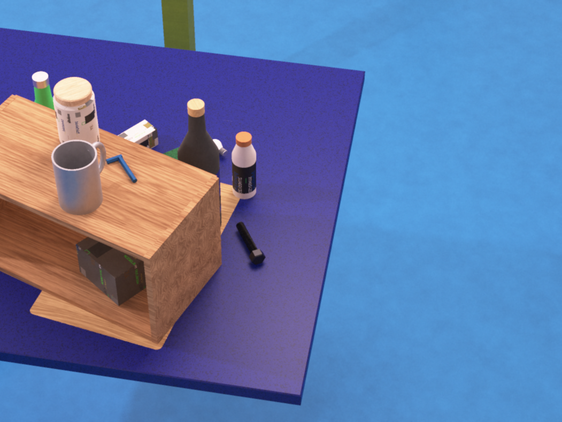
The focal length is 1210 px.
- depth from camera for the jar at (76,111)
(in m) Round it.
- Somewhere near 2.1 m.
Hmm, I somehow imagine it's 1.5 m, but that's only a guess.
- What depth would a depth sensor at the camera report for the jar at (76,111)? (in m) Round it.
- It's about 2.1 m away.
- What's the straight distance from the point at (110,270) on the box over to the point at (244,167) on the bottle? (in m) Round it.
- Roughly 0.4 m.
